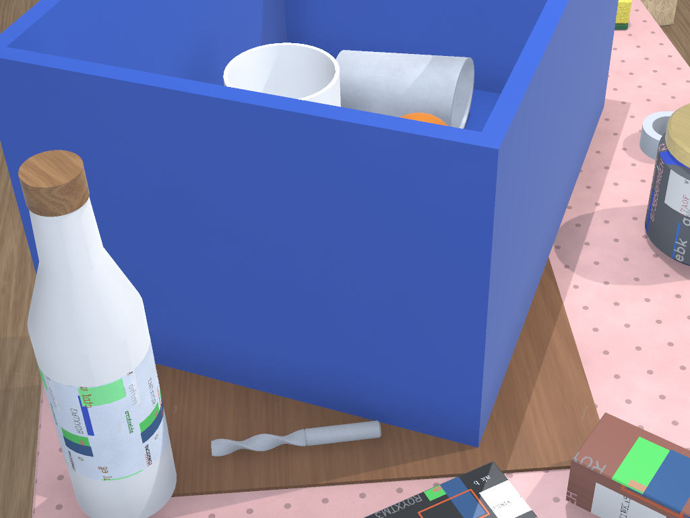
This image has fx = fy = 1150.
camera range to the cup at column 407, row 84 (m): 0.91
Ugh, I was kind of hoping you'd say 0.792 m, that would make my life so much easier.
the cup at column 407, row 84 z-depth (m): 0.91
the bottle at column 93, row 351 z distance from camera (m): 0.574
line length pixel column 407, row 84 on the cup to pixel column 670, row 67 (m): 0.274
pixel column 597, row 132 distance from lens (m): 0.957
